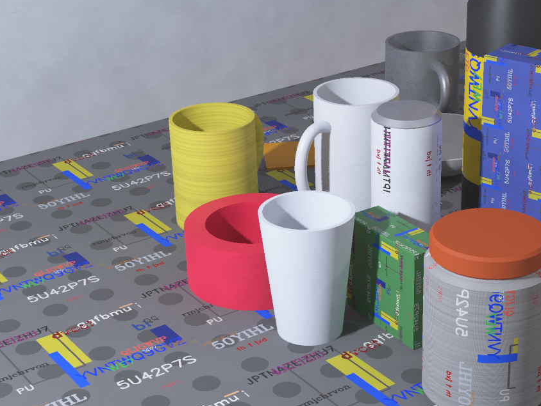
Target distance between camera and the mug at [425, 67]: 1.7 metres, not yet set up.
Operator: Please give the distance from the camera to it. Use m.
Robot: 1.217 metres
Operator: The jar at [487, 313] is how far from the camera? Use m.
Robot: 0.725 metres
